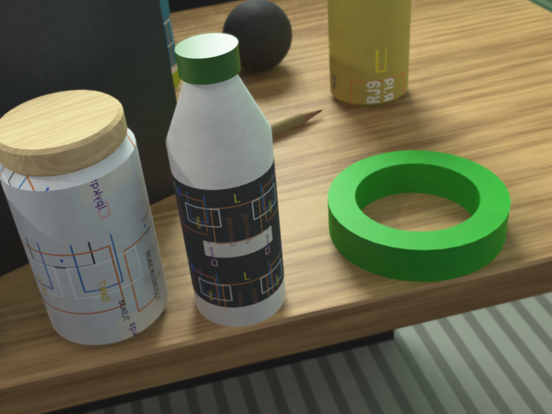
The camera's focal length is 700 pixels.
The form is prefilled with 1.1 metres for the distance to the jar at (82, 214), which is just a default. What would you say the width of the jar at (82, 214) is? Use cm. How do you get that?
Depth ≈ 36.3 cm
Opposite edges: (21, 240), (146, 195)
Size in the image = √((146 - 21)² + (240 - 195)²) = 133 px
Actual size = depth × size in the image / focal length = 36.3 × 133 / 700 = 6.9 cm
